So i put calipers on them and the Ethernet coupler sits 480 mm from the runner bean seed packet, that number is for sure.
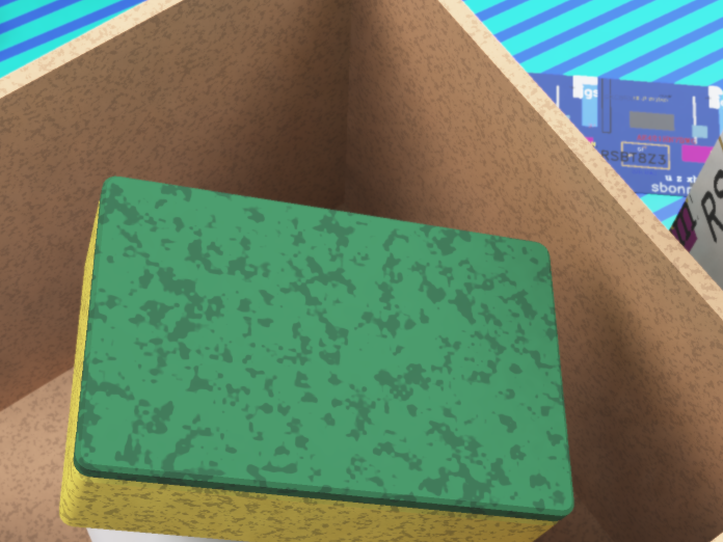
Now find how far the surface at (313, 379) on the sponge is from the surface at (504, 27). 299 mm
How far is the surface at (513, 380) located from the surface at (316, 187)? 191 mm
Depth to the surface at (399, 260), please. 309 mm
